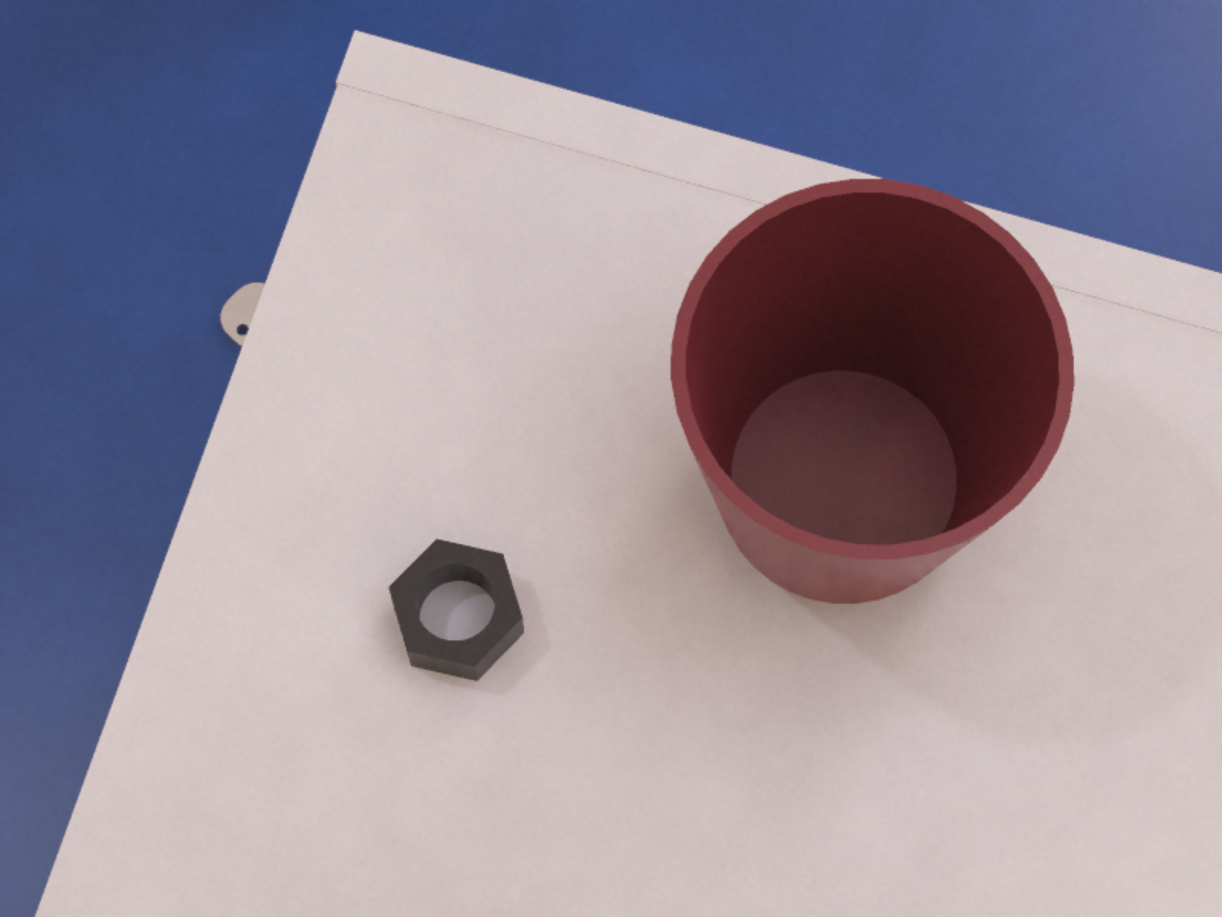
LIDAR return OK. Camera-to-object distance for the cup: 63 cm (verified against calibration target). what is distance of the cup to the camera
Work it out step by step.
Depth = 63.0 cm (given)
Answer: 63.0 cm
